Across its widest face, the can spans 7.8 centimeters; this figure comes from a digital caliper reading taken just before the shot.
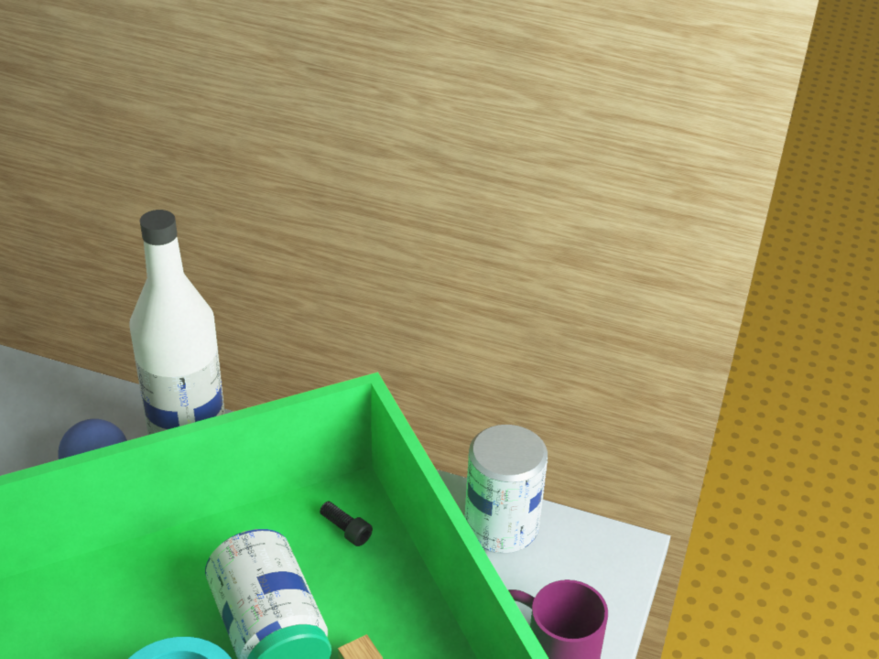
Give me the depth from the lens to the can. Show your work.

Real size ~ 7.8 cm (given)
Edge pixels: (467, 485), (542, 492)
Apparent size = sqrt((542 - 467)**2 + (492 - 485)**2) = 75 px
Focal length ~ 1270 px
Distance from the camera = focal length * real size / apparent size = 1270 * 7.8 / 75 = 132.1 cm
